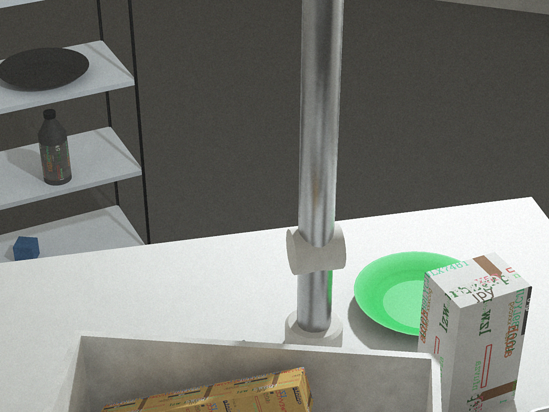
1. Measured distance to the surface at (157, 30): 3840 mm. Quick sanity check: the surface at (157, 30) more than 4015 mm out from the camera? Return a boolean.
false
